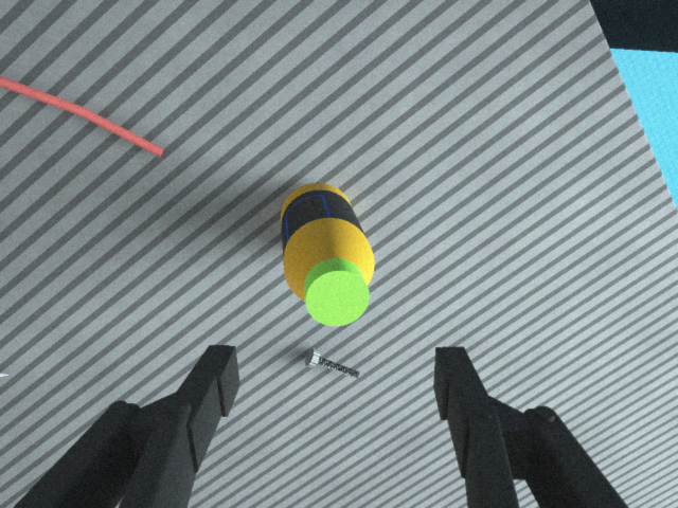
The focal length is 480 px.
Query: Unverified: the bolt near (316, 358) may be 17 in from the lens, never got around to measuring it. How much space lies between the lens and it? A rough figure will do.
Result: I'd say 14 in.
